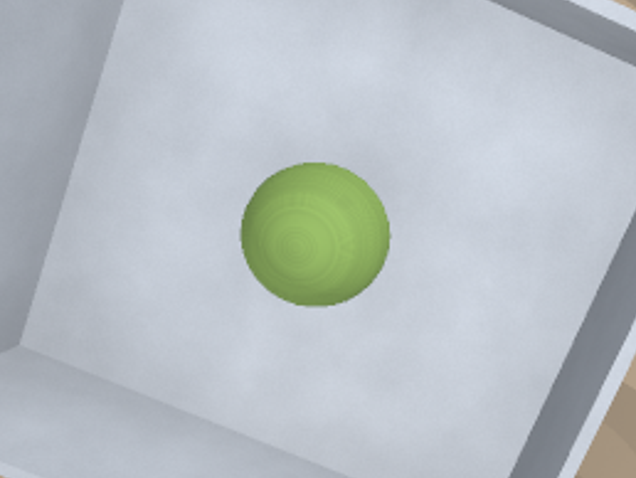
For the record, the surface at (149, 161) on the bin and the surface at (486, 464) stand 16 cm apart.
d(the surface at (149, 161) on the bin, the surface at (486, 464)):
16 cm
